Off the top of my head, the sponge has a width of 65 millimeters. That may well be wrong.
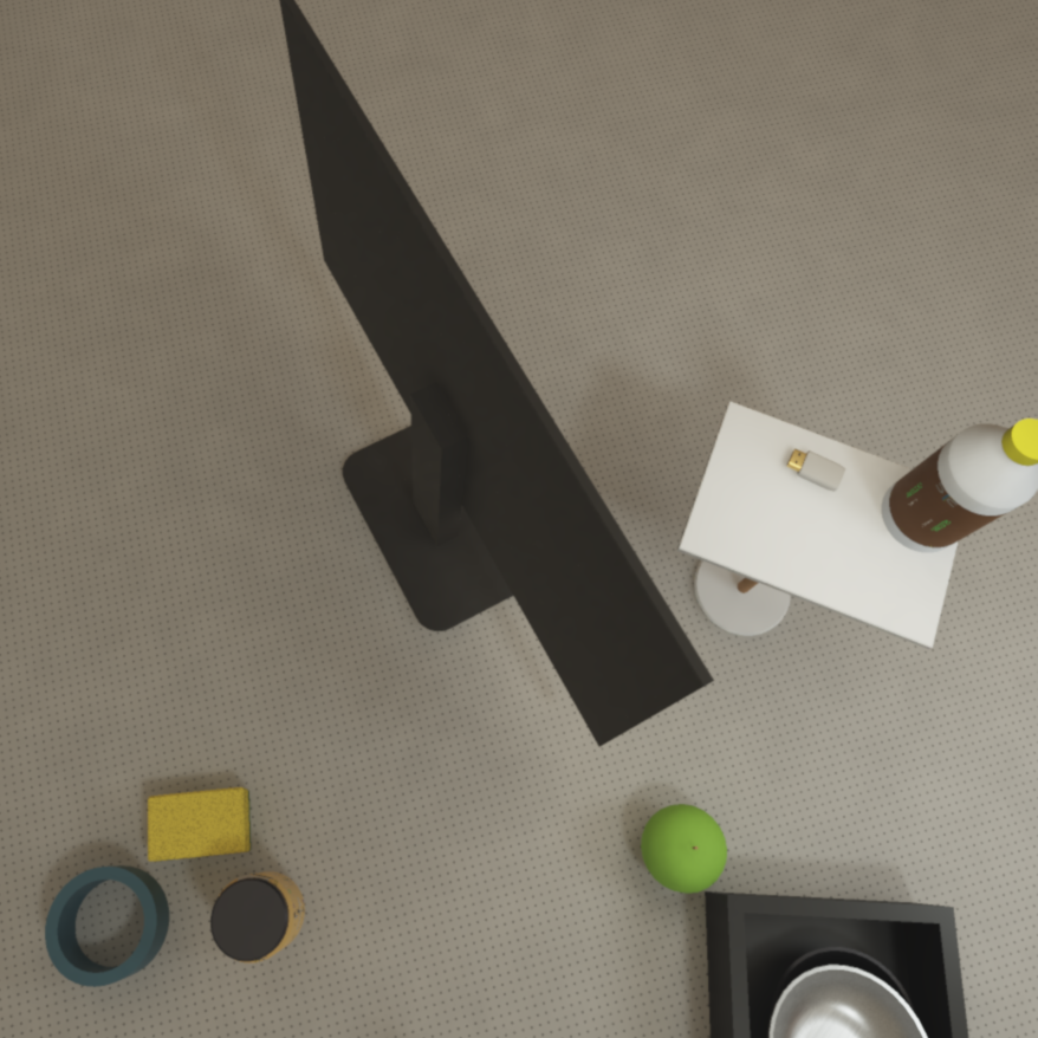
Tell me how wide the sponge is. Close to 57 millimeters.
